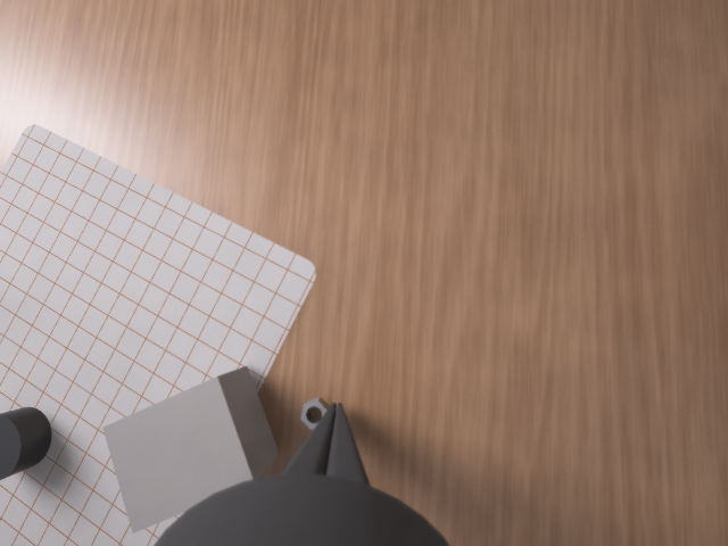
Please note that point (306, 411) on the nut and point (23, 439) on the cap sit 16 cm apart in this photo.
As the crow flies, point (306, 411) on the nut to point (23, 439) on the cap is 16 cm.
